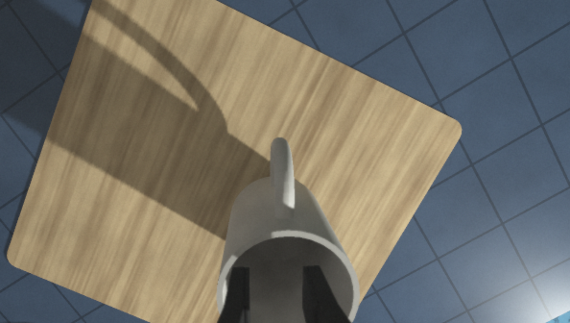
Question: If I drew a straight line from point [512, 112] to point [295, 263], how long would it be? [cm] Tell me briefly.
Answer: The vector from point [512, 112] to point [295, 263] has a length of 19.2 centimetres.

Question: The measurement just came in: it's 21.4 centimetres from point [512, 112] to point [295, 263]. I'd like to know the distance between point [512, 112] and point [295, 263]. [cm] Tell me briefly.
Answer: Point [512, 112] and point [295, 263] are 21.4 centimetres apart.

